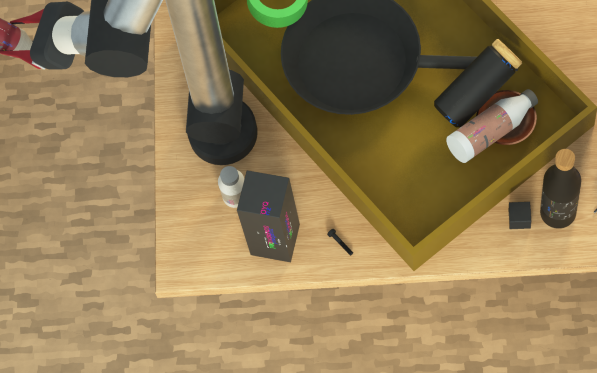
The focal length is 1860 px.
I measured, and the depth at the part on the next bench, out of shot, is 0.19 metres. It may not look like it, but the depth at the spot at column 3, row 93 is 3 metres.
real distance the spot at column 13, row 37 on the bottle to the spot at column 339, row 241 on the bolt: 0.47 metres
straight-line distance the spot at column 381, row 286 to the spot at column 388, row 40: 0.56 metres
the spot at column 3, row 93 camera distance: 3 metres
